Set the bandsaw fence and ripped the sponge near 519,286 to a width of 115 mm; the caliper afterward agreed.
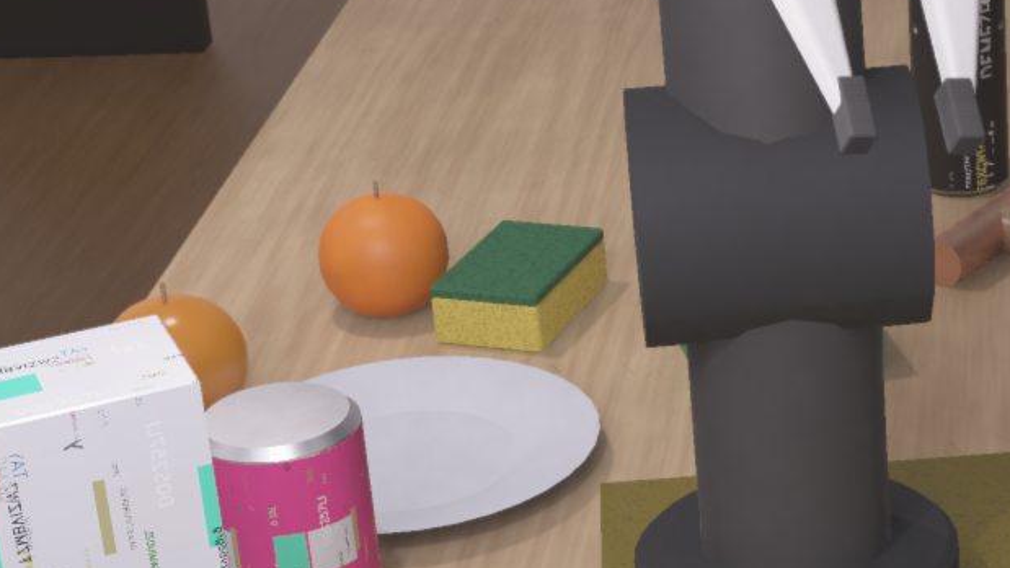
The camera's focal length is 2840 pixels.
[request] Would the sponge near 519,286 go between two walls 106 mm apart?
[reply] nope
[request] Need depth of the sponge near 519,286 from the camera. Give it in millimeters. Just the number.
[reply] 1930
